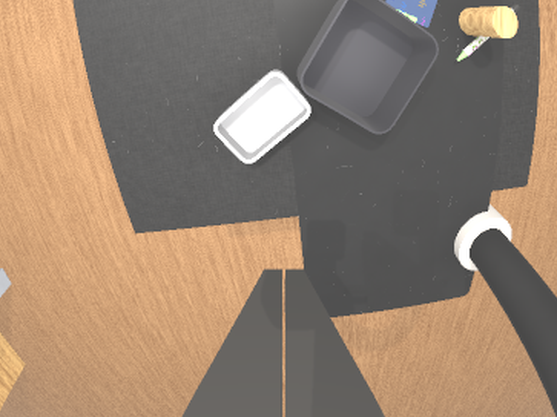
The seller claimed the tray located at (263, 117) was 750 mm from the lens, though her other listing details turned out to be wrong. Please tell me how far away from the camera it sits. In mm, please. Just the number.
353
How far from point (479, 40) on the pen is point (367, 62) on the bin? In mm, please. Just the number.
135
